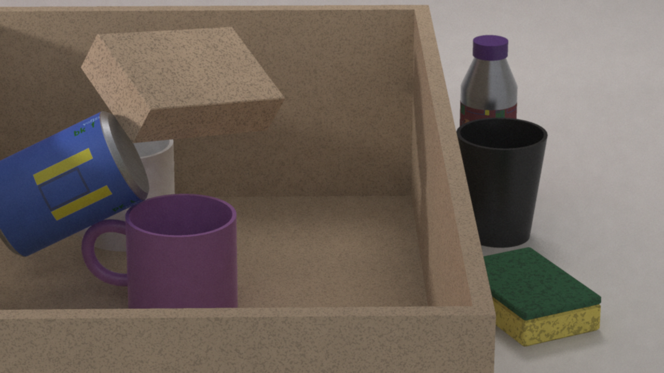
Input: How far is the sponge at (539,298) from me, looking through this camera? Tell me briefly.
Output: It's roughly 1.67m from the lens.
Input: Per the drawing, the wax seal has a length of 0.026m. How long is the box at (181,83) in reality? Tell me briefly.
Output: close to 0.14m
